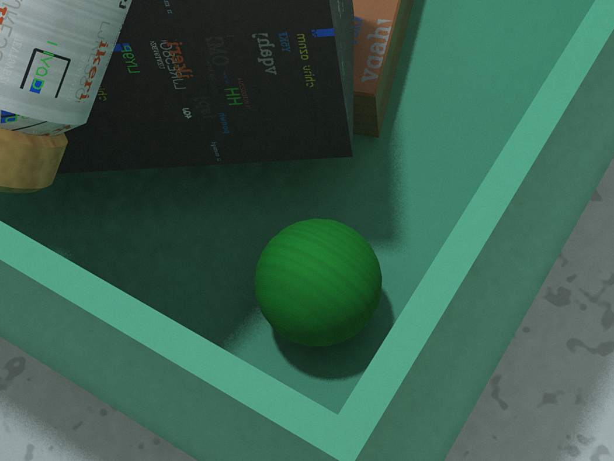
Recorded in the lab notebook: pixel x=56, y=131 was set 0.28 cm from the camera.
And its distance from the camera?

I think there's been a mix-up: it looks like 22.9 cm, not 0.28 cm.

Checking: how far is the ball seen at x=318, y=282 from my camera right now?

27.3 cm

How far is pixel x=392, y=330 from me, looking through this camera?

17.8 cm

